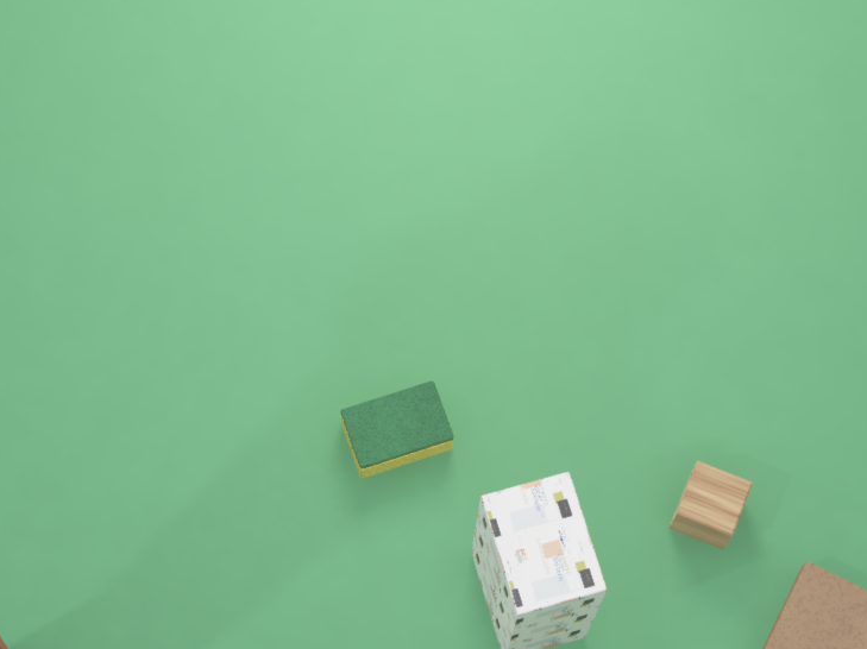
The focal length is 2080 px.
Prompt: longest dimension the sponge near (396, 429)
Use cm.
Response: 9 centimetres

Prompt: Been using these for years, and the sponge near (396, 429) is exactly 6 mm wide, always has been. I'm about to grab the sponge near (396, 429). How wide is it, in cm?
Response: I think there's been a mix-up: it looks like 6 centimetres, not 6 mm.

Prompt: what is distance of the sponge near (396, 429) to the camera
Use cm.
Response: 179 centimetres

